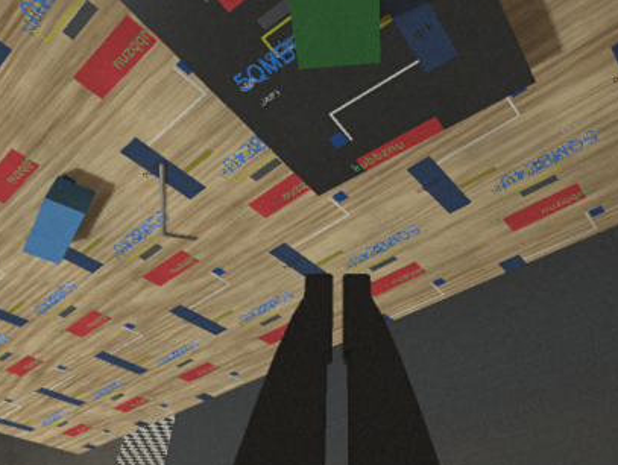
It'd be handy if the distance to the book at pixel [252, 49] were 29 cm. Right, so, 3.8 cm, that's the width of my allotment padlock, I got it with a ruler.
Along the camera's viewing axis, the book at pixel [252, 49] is 28.2 cm out.
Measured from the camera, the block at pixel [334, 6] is 22.1 cm away.
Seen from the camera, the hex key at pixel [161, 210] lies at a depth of 41.4 cm.
